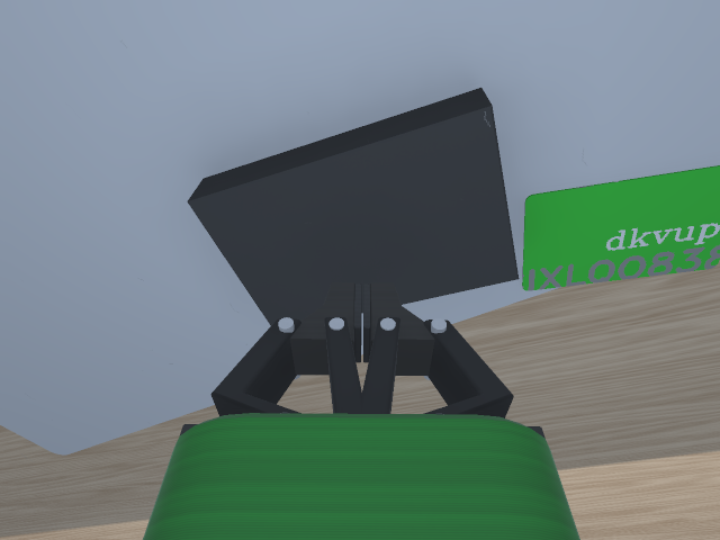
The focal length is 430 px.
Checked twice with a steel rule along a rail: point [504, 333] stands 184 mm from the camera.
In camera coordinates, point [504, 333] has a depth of 184 mm.
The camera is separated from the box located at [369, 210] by 129 mm.
